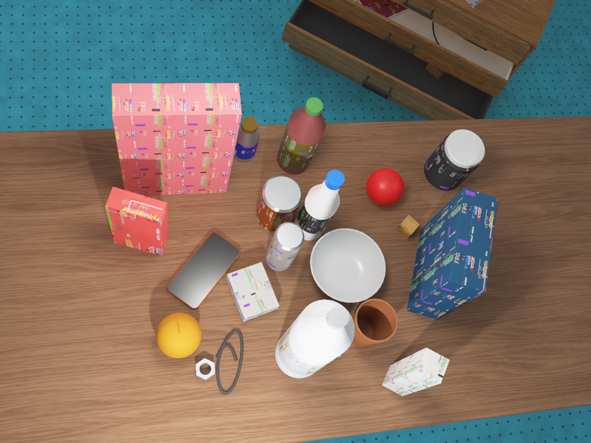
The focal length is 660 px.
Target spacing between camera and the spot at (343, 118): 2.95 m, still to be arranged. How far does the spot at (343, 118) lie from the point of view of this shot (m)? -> 2.48
